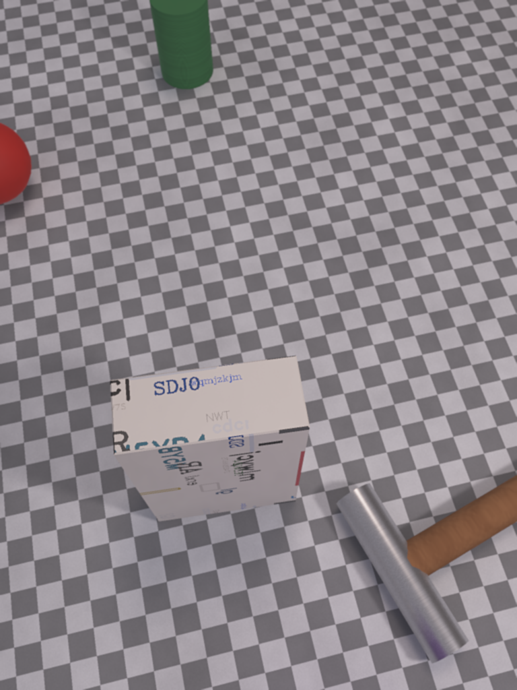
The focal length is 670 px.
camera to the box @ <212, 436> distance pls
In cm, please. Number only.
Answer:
32
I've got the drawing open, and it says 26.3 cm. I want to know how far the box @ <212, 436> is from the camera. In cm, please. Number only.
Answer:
26.3
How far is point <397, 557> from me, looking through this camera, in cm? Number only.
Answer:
34.5
